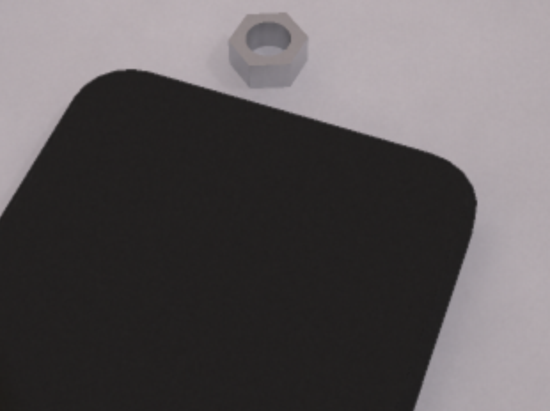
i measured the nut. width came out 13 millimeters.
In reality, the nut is 13 millimeters wide.
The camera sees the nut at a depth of 219 millimeters.
